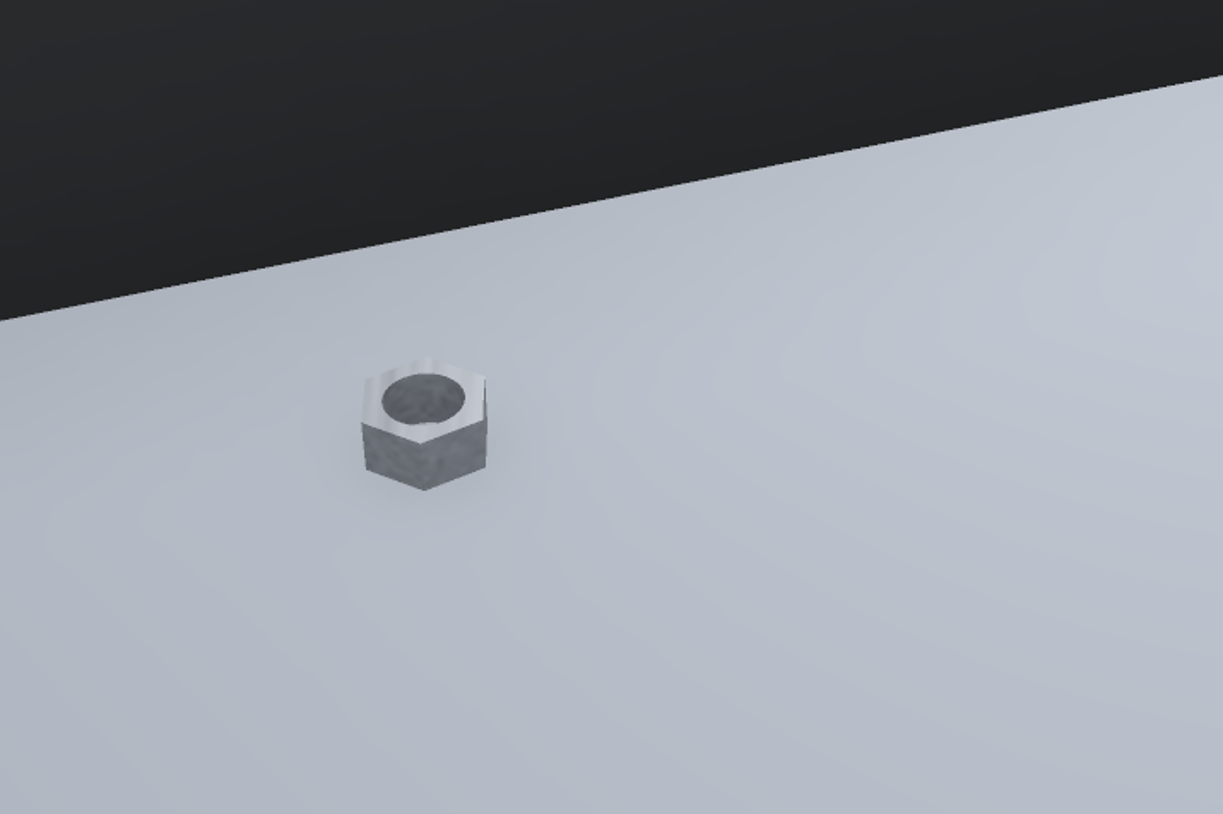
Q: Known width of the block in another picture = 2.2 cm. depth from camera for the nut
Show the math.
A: Real size ≈ 1.3 cm
Edge pixels: (361, 424), (486, 424)
Size in pixels = 486 - 361 = 125 px
Focal length ≈ 2740 px
Depth = focal length * real size / size in pixels = 2740 * 1.3 / 125 = 28.5 cm
